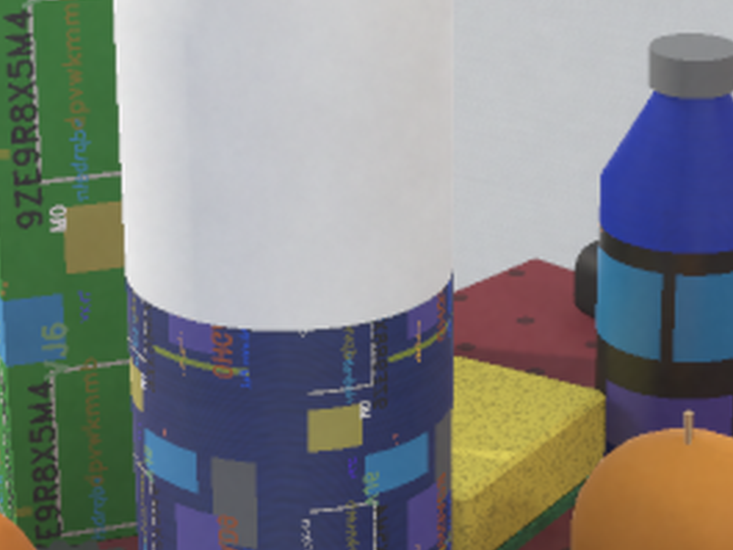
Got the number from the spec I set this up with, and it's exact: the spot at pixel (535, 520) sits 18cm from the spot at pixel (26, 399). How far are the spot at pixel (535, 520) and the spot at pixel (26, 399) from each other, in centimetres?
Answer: 18
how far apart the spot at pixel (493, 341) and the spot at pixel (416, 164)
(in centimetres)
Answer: 40.4
